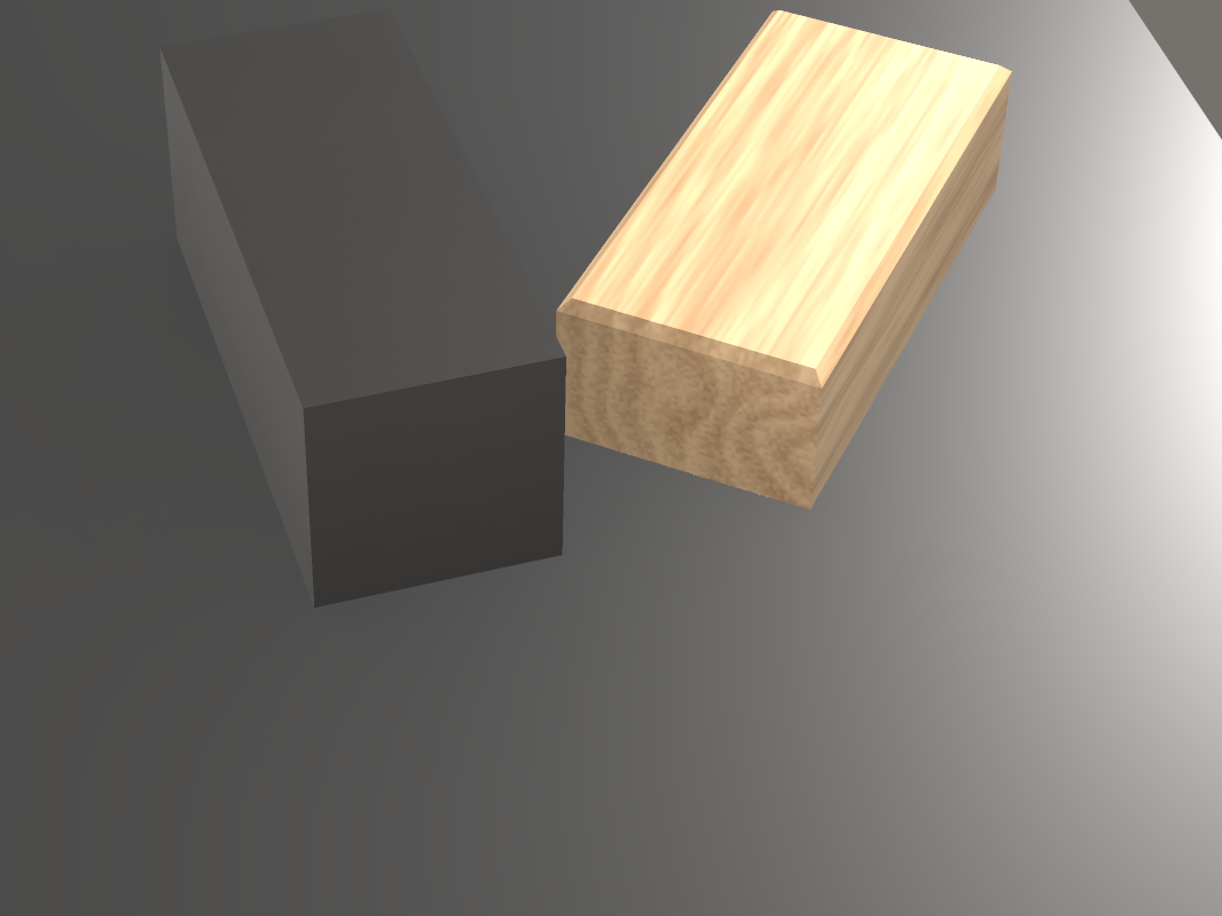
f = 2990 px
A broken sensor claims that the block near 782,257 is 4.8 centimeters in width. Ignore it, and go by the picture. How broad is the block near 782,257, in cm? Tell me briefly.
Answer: Around 4 centimeters across.
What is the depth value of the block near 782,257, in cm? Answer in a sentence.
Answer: It's 37.3 centimeters away.
